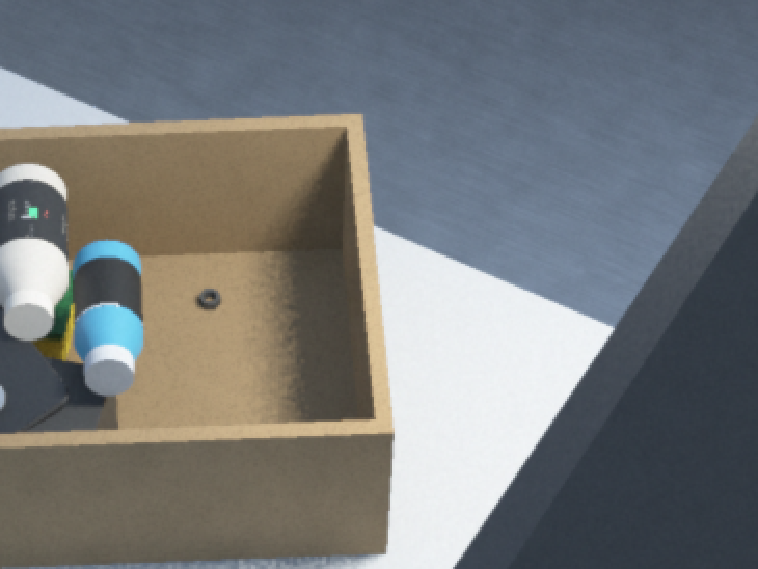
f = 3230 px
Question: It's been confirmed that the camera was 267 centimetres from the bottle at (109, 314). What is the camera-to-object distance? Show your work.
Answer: Distance from the camera ≈ 267.0 cm (from the question)
Answer: 267.0 cm
